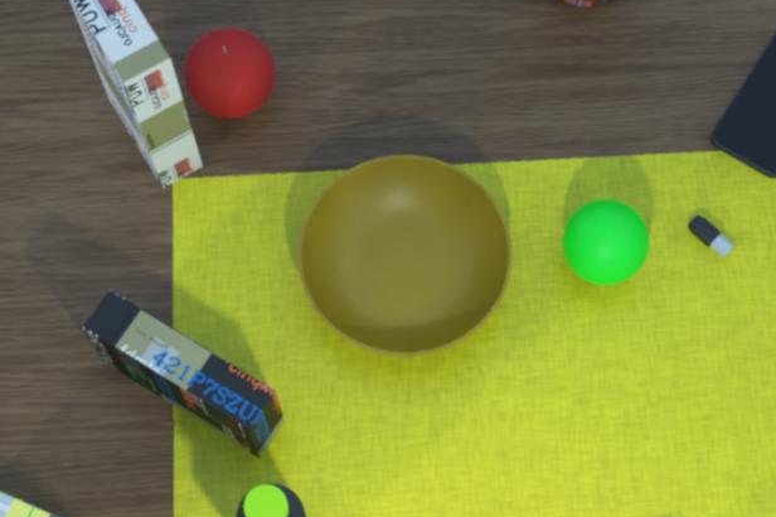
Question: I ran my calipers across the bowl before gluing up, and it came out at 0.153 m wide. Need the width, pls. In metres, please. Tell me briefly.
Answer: Using the given value, 0.153 m.

